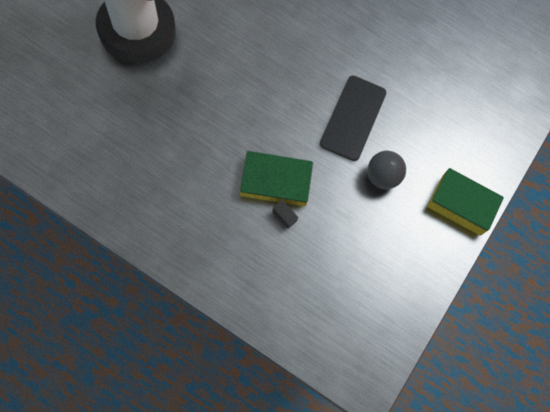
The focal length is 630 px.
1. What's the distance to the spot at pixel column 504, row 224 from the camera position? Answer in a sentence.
The camera is 1.966 meters from the spot at pixel column 504, row 224.
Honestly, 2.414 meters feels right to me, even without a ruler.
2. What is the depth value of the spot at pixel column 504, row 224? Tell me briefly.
Around 1.966 meters.
